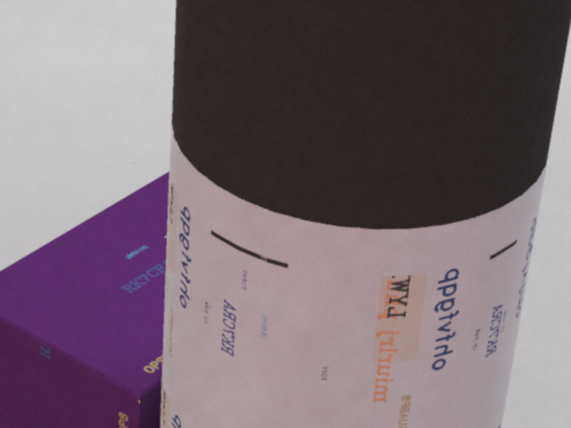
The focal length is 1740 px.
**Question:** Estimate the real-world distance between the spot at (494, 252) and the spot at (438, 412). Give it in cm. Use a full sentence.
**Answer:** From the spot at (494, 252) to the spot at (438, 412) it is 4.3 centimetres.

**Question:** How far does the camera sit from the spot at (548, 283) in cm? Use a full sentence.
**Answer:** The distance between the lens and the spot at (548, 283) is 63.7 centimetres.

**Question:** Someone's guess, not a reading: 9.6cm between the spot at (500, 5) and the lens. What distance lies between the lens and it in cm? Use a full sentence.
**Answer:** The z-distance from the camera to the spot at (500, 5) is 35.1 centimetres.

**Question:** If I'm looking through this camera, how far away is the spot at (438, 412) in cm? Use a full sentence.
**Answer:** The distance between the lens and the spot at (438, 412) is 40.7 centimetres.

